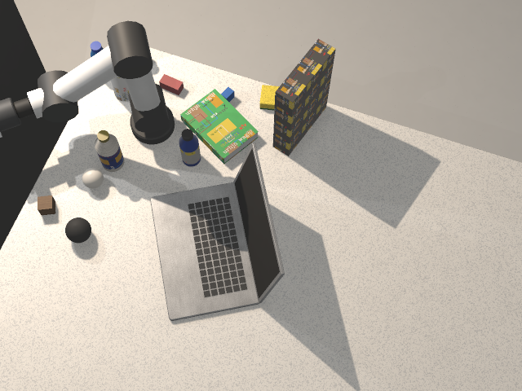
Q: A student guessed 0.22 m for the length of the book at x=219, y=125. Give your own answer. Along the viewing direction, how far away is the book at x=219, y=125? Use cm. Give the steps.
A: Actual size: about 19.2 cm
Edge pixels: (196, 102), (242, 149)
Apparent size = sqrt((242 - 196)^2 + (149 - 102)^2) = 66 px
Focal length: about 770 px
Distance = focal length * actual size / apparent size = 770 * 19.2 / 66 = 224.0 cm
